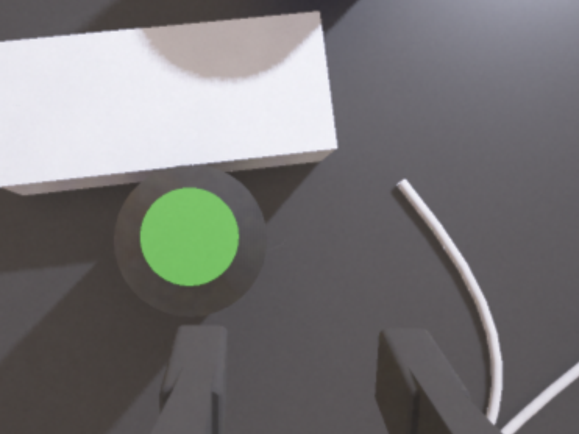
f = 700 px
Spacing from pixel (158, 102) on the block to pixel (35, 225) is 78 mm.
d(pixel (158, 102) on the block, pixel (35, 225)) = 78 mm.
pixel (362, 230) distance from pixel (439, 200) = 37 mm.
